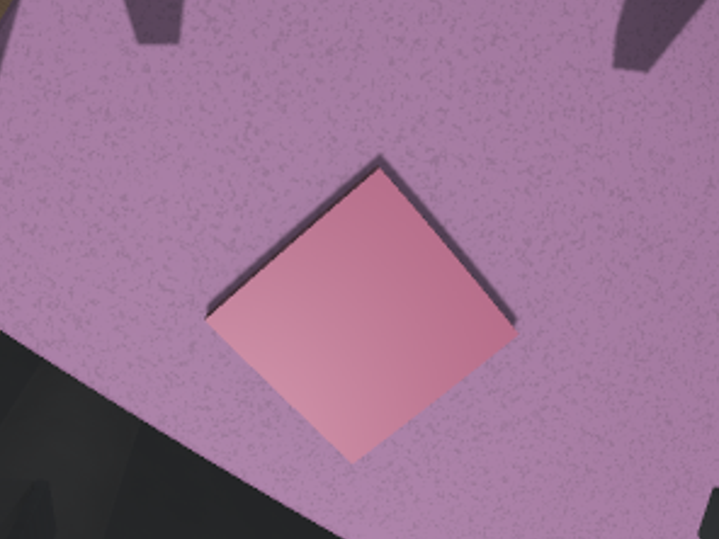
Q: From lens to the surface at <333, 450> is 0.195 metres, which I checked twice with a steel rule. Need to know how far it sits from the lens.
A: 0.195 metres
